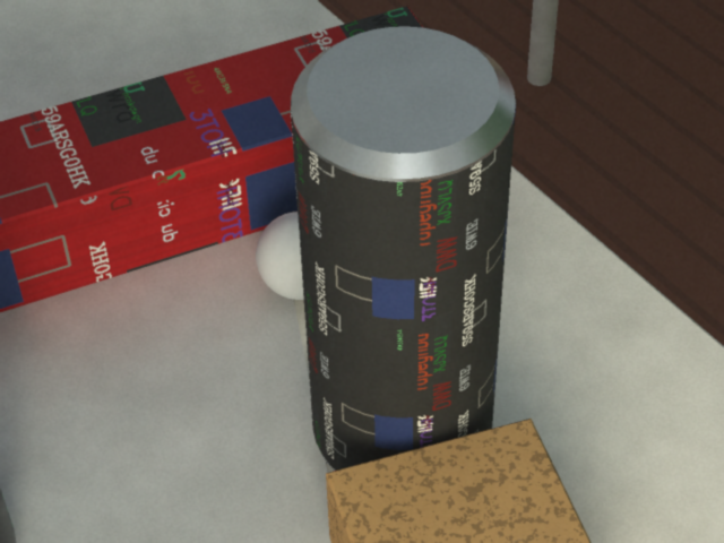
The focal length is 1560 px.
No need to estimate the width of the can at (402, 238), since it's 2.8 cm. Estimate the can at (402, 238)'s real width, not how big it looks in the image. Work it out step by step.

Physical span = 2.8 cm (given)
There's nothing to calculate: the width is 2.8 cm.
